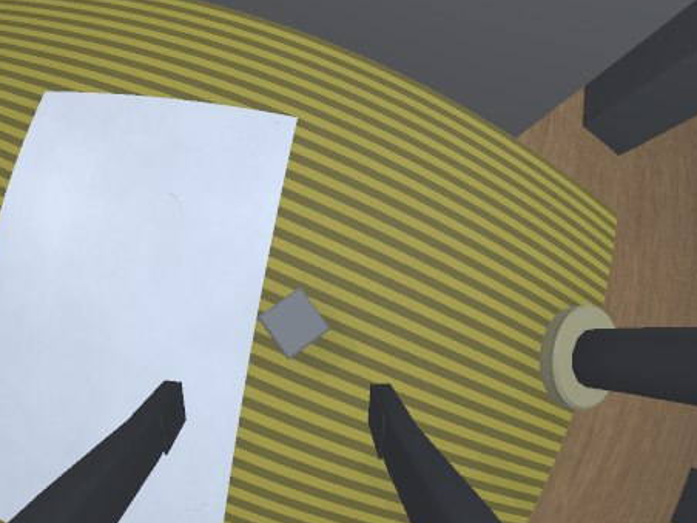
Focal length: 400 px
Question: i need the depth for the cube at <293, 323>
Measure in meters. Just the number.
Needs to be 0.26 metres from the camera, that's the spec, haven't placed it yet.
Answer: 0.231

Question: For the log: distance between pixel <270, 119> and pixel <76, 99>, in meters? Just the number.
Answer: 0.168

